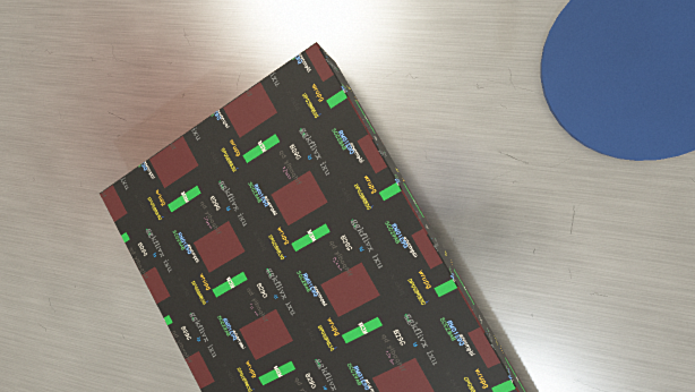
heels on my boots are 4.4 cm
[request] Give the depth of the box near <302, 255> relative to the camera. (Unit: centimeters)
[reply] 21.4
